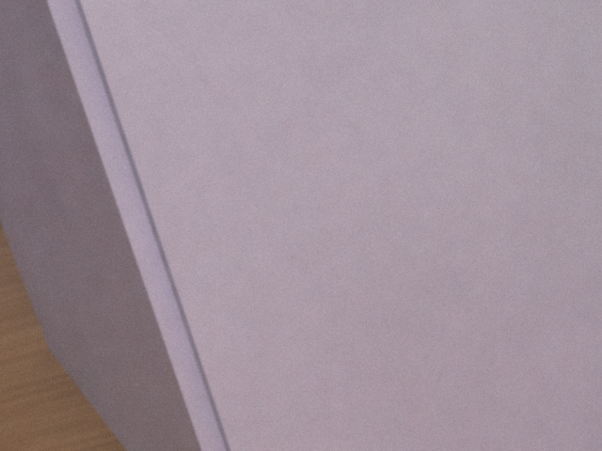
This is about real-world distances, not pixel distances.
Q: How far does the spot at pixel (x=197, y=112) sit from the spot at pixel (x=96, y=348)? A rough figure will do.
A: About 10 centimeters.
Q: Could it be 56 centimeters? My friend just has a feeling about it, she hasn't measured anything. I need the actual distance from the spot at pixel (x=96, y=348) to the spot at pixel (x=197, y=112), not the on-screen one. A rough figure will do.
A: About 10 centimeters.
